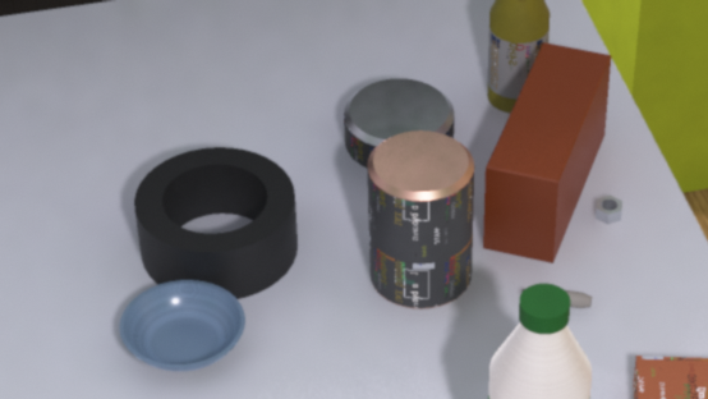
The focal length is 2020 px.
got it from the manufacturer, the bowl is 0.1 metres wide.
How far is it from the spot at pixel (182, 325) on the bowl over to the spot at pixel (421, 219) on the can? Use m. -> 0.22
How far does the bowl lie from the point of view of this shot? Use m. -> 1.66
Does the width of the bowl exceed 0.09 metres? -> yes
